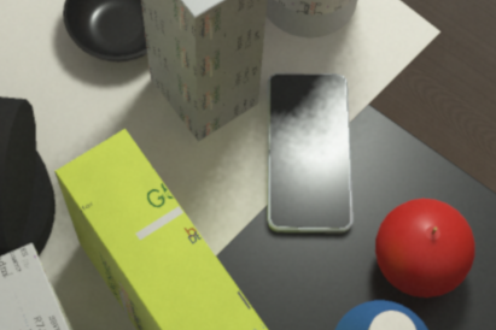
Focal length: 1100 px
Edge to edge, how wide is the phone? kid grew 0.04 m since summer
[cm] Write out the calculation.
Depth: about 91.0 cm
Edge pixels: (267, 153), (349, 151)
Size in the image = sqrt((349 - 267)^2 + (153 - 151)^2) = 82 px
Physical size = depth * size in the image / focal length = 91.0 * 82 / 1100 = 6.8 cm
